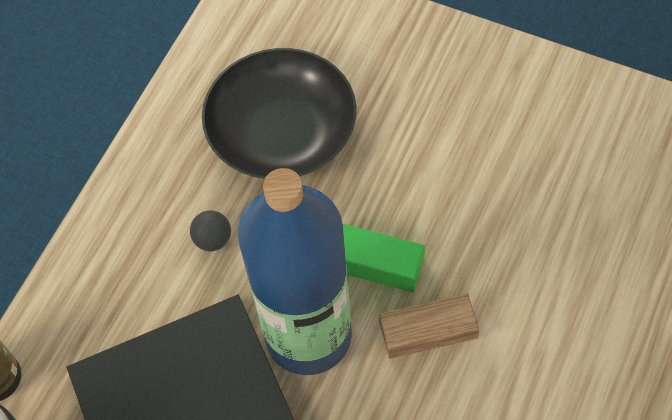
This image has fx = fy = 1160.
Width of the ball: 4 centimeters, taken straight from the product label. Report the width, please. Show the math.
Physical size = 4.0 cm (as stated)
No estimate is needed, so the answer is 4.0 cm.
